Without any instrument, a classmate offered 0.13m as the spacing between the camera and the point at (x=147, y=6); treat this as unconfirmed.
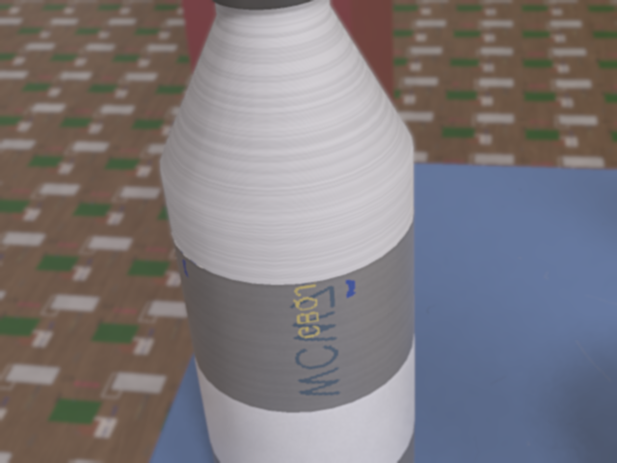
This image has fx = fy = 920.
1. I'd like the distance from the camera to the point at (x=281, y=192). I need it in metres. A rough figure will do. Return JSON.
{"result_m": 0.2}
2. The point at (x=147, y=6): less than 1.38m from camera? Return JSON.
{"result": false}
